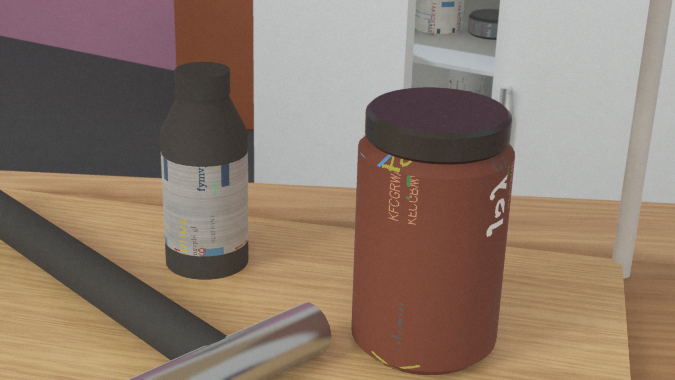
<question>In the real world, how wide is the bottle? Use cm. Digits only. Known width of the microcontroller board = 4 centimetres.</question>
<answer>5</answer>
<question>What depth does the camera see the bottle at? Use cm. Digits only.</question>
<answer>58</answer>
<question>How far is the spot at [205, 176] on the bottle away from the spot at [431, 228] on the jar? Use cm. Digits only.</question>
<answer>15</answer>
